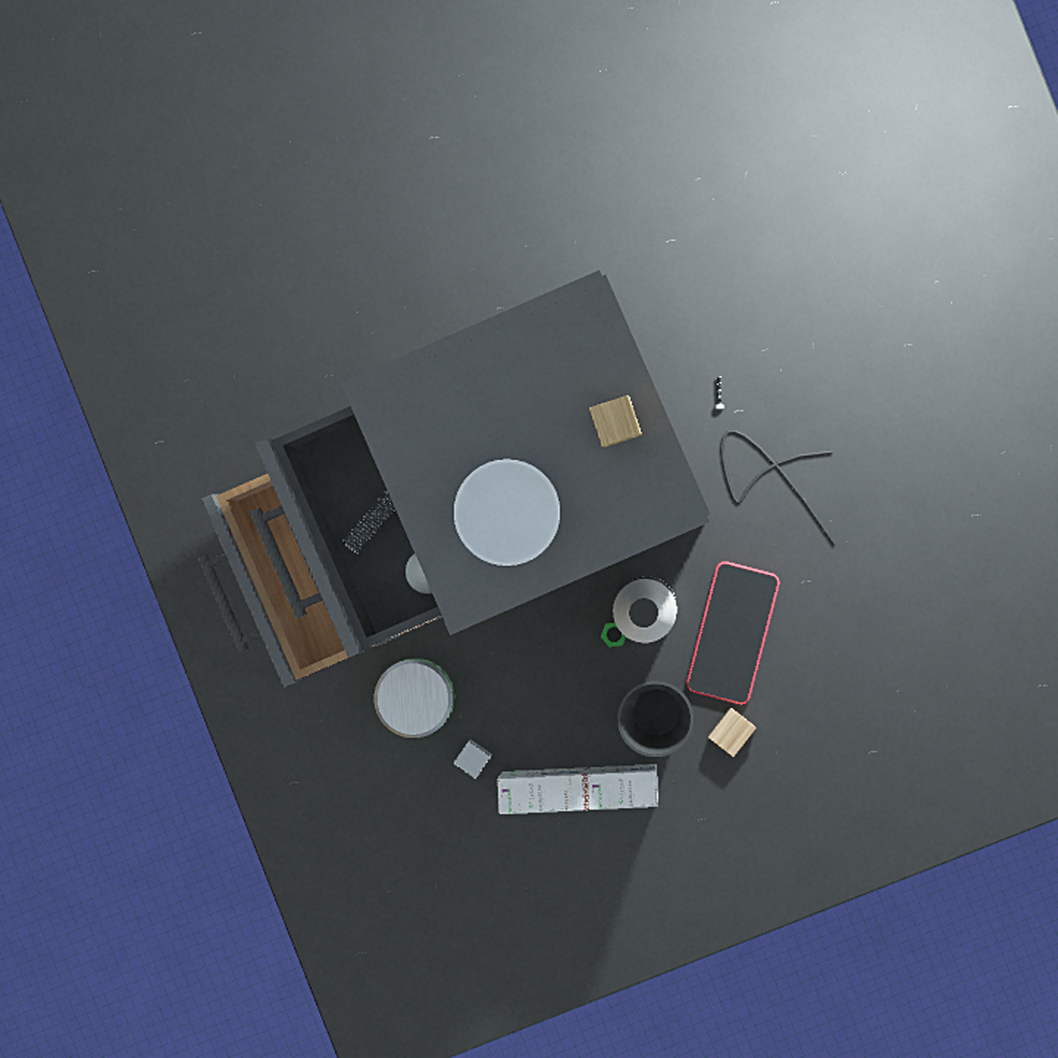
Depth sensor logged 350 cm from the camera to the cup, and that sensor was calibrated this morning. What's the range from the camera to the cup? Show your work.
Distance ≈ 350.0 cm, as given
So the depth is 350.0 cm.
